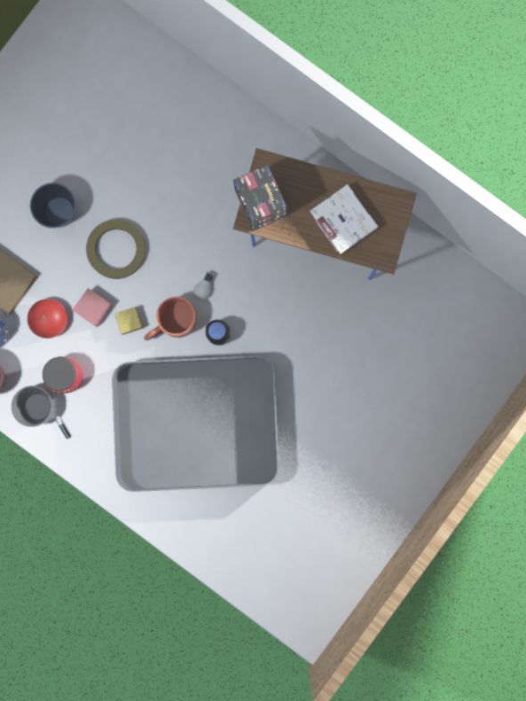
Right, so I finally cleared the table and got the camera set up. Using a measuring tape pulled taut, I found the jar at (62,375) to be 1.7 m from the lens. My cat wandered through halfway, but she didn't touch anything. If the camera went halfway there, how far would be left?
0.85 m

